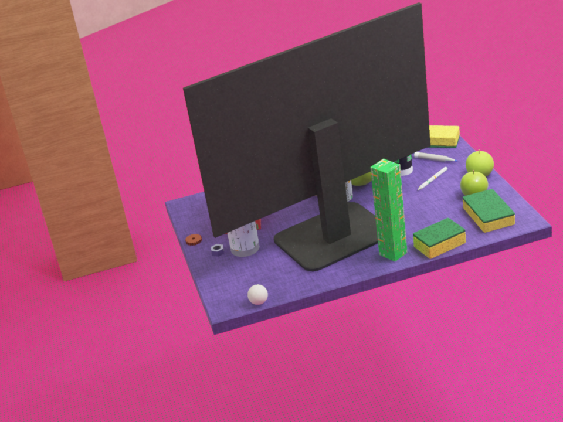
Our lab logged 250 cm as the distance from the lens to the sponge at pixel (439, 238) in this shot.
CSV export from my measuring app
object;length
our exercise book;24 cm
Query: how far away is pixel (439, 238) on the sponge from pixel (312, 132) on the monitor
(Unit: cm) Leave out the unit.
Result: 41
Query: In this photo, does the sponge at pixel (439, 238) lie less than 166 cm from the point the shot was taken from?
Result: Nope.
